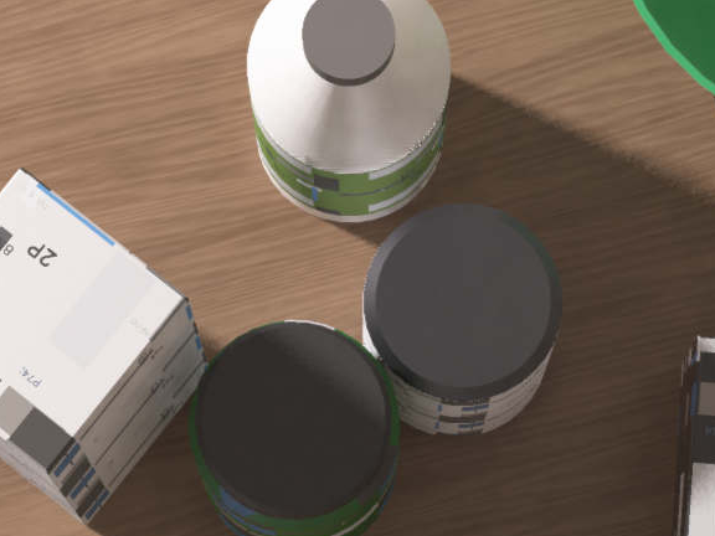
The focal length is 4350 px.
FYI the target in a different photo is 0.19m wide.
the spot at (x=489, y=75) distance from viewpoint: 1.57m
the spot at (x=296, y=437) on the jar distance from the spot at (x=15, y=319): 0.11m
